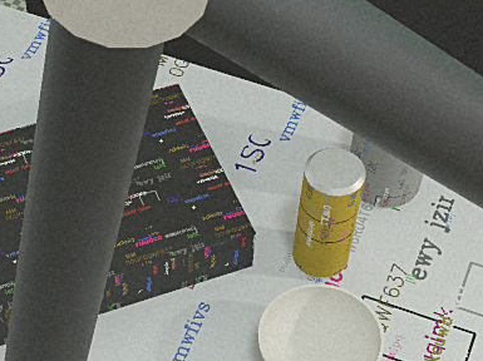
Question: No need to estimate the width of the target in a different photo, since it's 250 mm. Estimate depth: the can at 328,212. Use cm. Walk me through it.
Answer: Actual size ~ 5.2 cm
Opposite edges: (299, 208), (357, 218)
Apparent size = sqrt((357 - 299)**2 + (218 - 208)**2) = 59 px
Focal length ~ 1250 px
Depth = focal length * actual size / apparent size = 1250 * 5.2 / 59 = 110.2 cm
